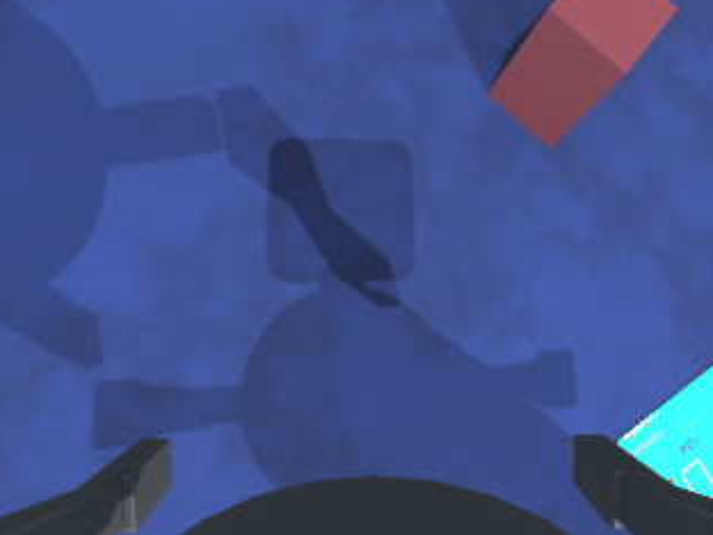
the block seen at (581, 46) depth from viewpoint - 0.199 m
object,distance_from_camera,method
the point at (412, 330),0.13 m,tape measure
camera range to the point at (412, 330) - 0.13 m
